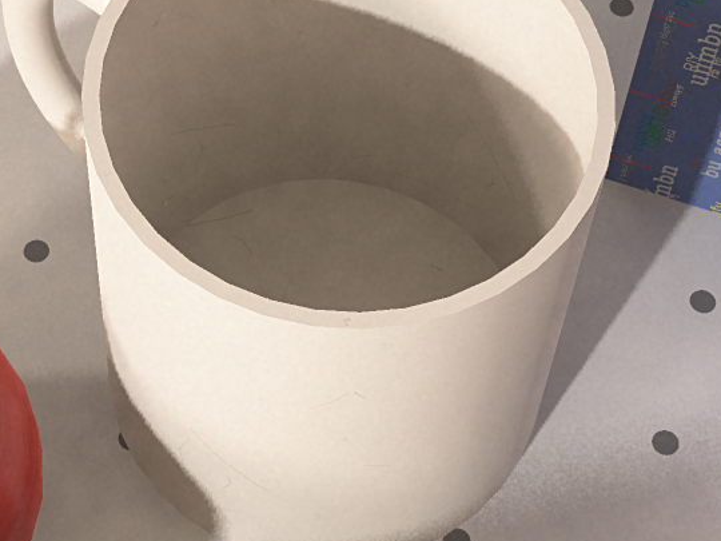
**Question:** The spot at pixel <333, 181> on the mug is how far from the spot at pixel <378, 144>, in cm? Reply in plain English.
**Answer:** I get 1.9 cm.

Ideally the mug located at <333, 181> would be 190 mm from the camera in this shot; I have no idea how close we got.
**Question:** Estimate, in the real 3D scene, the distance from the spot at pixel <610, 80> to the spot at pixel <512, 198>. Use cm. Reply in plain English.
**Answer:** The distance is about 7.2 cm.

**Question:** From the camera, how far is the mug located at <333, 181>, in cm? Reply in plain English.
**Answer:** I'd say 48.3 cm.

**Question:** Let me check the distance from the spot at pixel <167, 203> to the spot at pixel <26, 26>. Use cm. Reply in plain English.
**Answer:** Approximately 5.1 cm.

